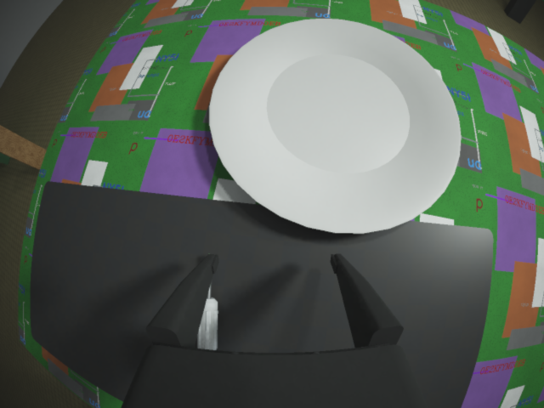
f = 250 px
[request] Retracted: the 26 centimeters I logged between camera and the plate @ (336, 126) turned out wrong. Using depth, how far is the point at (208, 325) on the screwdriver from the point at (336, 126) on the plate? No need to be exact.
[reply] About 21 centimeters
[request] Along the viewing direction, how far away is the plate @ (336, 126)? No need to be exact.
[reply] About 22 centimeters
